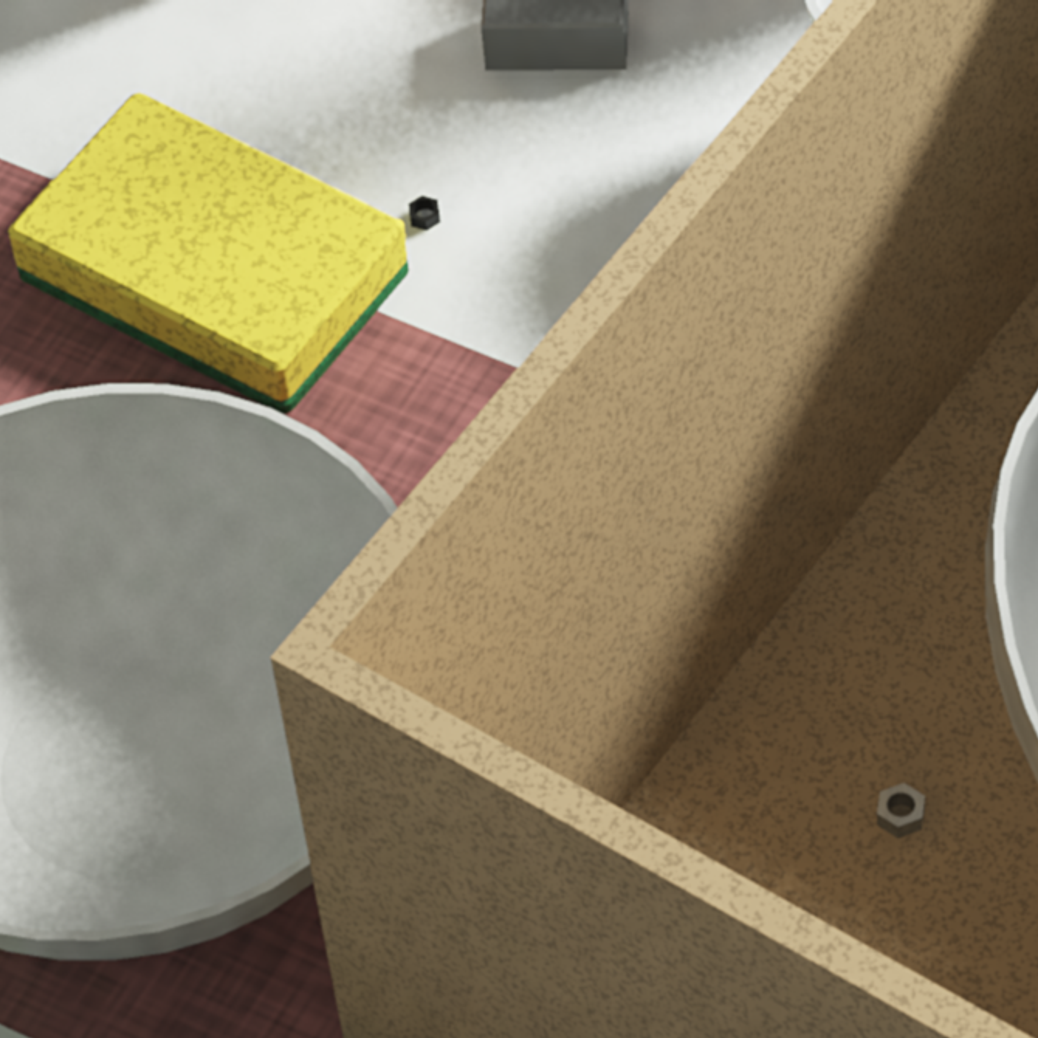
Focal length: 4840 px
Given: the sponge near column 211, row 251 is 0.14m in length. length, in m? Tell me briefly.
0.14m end to end.
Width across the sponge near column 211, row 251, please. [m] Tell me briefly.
0.09m
